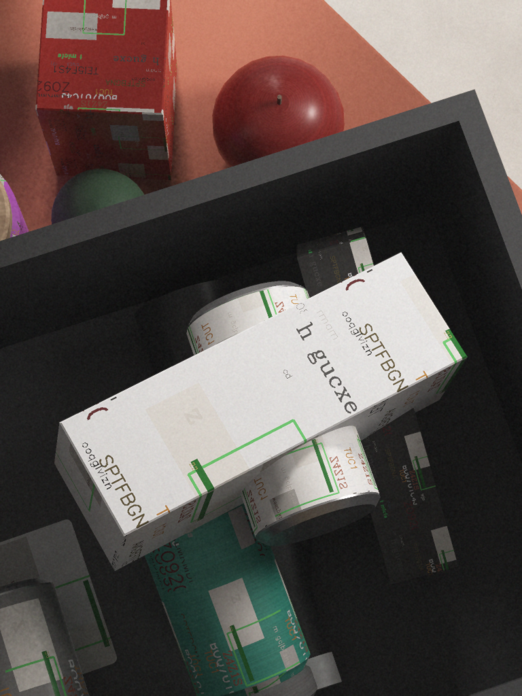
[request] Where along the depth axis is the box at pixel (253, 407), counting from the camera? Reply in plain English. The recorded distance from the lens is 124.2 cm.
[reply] It's 124.2 cm, as stated.
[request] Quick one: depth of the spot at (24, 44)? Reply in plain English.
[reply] It's 152.5 cm away.
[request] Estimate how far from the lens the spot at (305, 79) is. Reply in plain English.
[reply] The camera is 143.3 cm from the spot at (305, 79).
